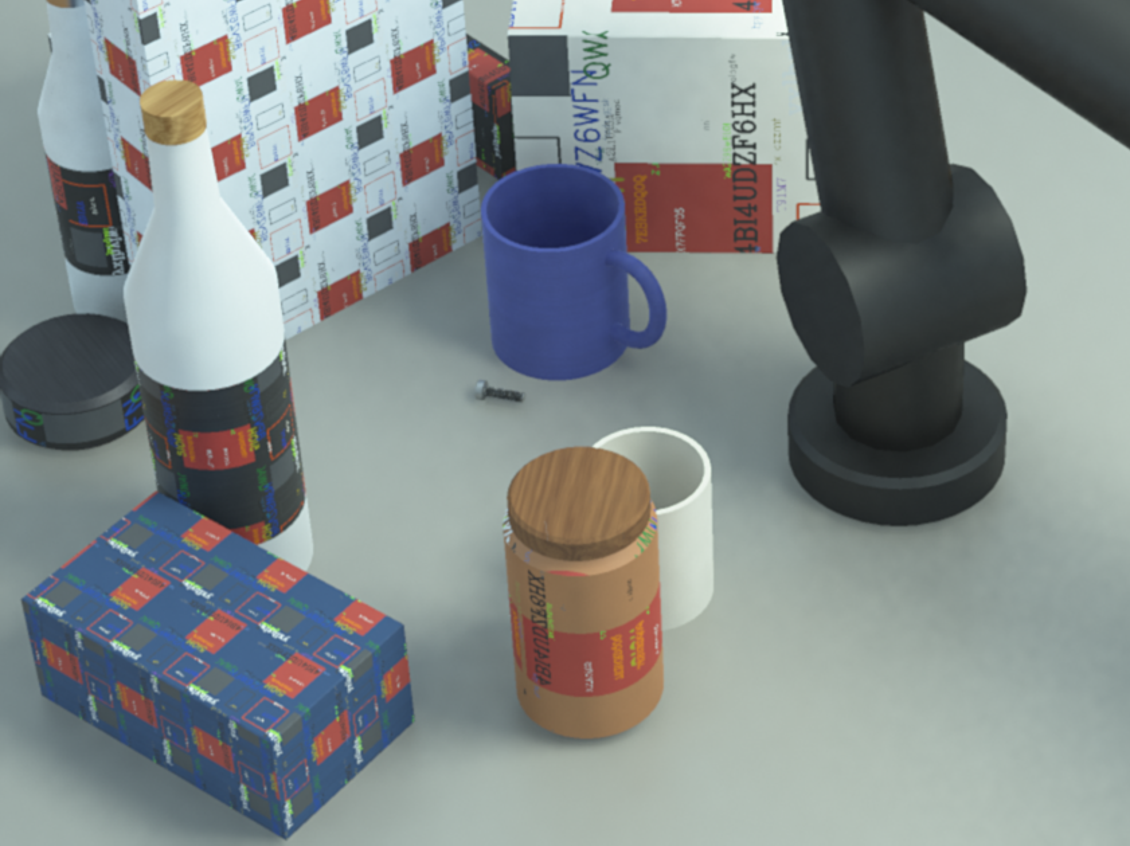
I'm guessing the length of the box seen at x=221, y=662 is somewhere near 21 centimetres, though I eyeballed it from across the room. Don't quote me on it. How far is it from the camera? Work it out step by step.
True size ≈ 18.5 cm
Endpoints: (63, 565), (380, 753)
Size in the image = √((380 - 63)² + (753 - 565)²) = 369 px
Focal length ≈ 3300 px
Depth = focal length · true size / size in the image = 3300 · 18.5 / 369 = 165.4 cm
